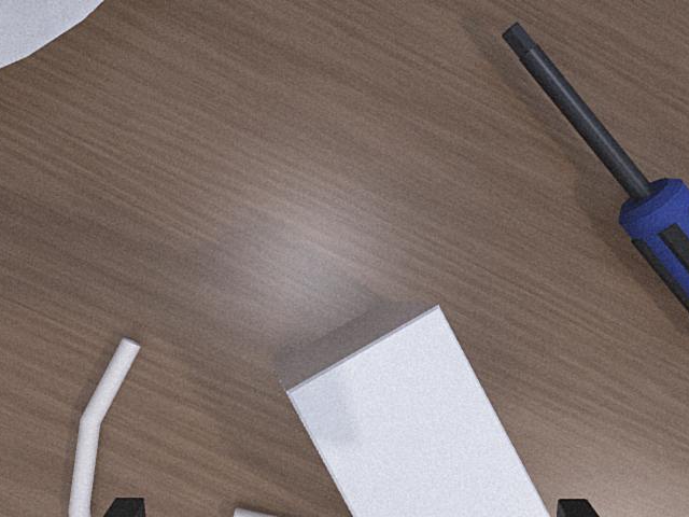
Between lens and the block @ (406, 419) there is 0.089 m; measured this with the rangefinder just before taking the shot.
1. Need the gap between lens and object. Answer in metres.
0.089
